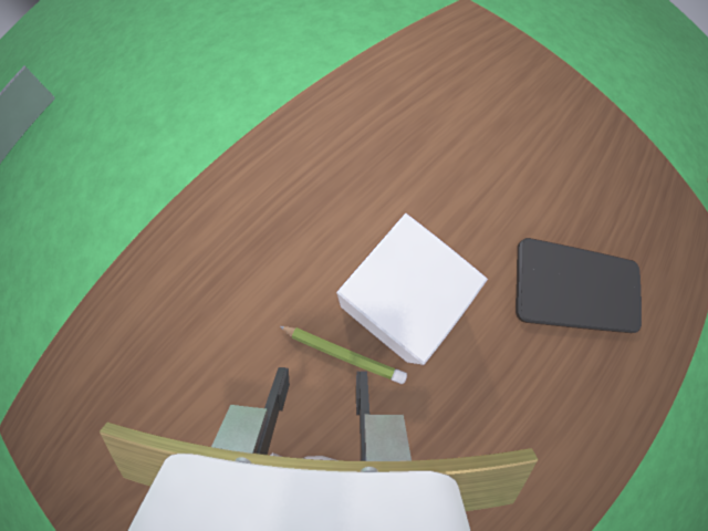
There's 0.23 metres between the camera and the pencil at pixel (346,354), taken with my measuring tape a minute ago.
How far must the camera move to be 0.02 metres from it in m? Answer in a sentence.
It works out to 0.21 metres.

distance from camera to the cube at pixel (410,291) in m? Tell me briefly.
0.186 metres.

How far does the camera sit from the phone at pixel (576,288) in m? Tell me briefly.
0.241 metres.

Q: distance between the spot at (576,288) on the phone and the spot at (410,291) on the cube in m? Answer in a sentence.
It comes to 0.163 metres.

